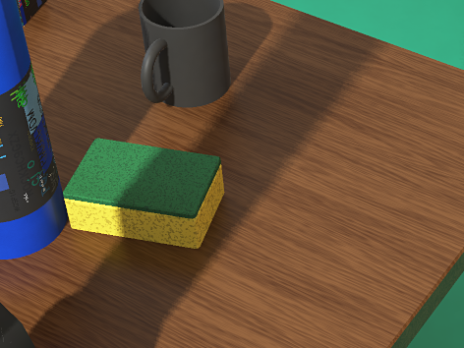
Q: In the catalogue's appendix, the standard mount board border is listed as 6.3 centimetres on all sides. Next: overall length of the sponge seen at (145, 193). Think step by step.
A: Depth ≈ 94.0 cm
Edge pixels: (70, 180), (218, 204)
Size in the image = √((218 − 70)² + (204 − 180)²) = 150 px
Focal length ≈ 1160 px
True size = depth × size in the image ÷ focal length = 94.0 × 150 ÷ 1160 = 12.2 cm
